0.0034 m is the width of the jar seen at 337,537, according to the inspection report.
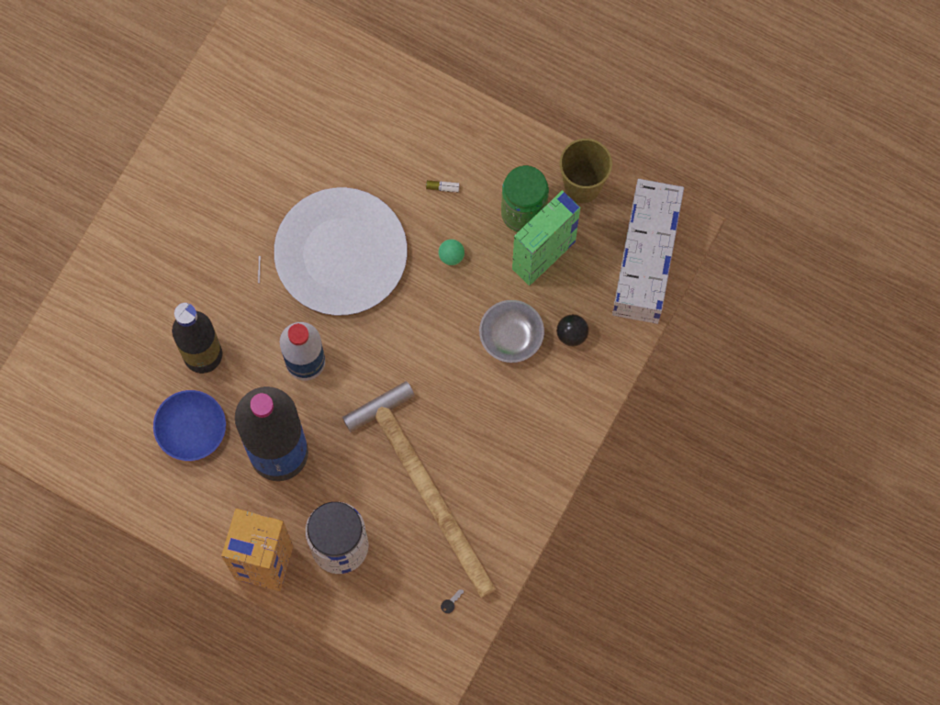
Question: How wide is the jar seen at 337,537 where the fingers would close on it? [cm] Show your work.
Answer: 0.0034 m can't be right, so I'll go by the picture.
Depth ≈ 340.0 cm
Opposite edges: (309, 544), (366, 530)
Size in pixels = √((366 − 309)² + (544 − 530)²) = 59 px
Focal length ≈ 2410 px
Physical size = depth × size in pixels / focal length = 340.0 × 59 / 2410 = 8.3 cm
